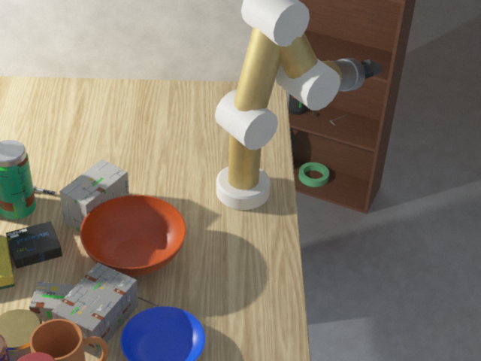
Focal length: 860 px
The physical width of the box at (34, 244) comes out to 0.08 metres.
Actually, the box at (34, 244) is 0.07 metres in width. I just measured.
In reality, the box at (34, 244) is 0.07 metres wide.
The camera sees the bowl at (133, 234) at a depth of 1.31 metres.
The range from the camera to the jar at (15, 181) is 1.28 metres.
